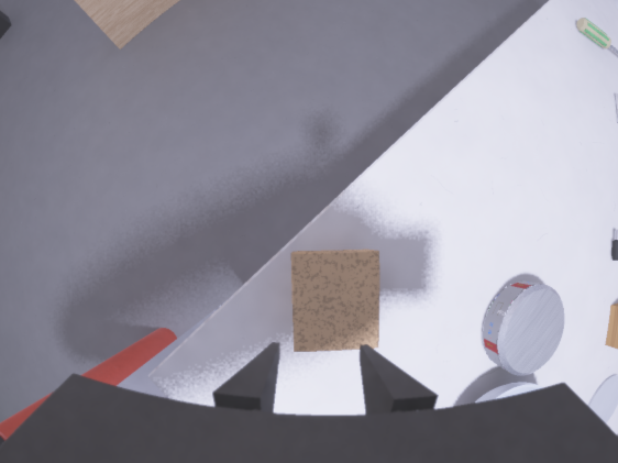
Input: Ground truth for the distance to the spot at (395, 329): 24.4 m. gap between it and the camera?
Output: Roughly 24.4 cm. The 24.4 m figure must have the wrong number or unit.
